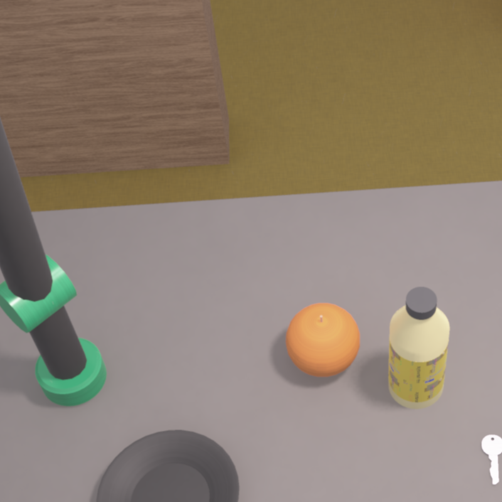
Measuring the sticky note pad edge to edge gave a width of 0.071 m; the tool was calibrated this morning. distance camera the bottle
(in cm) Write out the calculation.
Actual span ~ 5.8 cm
Edges: (389, 346), (447, 349)
Apparent span = sqrt((447 - 389)**2 + (349 - 346)**2) = 58 px
Focal length ~ 1050 px
Depth = focal length * actual span / apparent span = 1050 * 5.8 / 58 = 105.0 cm
